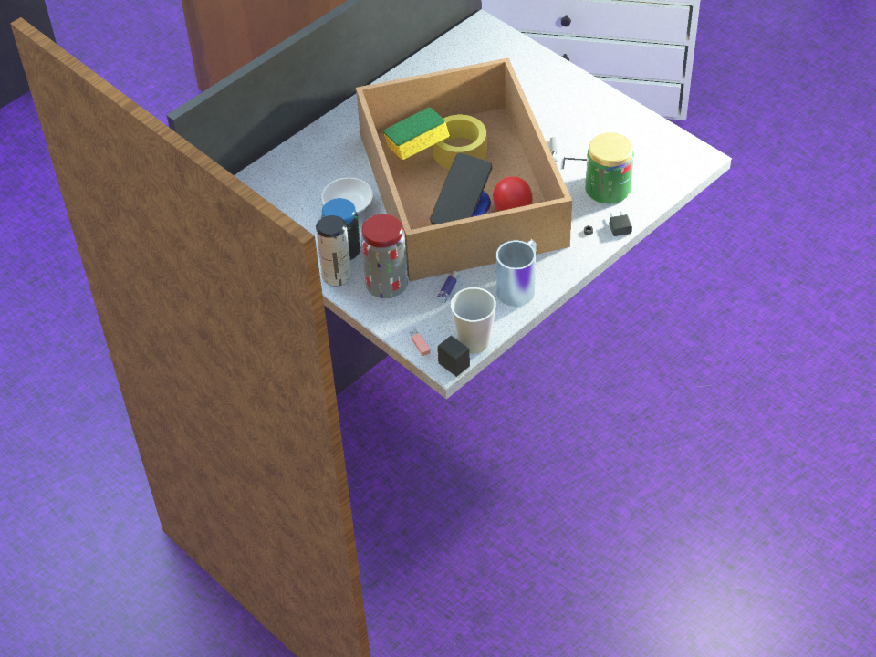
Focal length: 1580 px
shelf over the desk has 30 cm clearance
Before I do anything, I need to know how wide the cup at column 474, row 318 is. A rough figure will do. 7 cm
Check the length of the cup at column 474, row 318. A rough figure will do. 11 cm
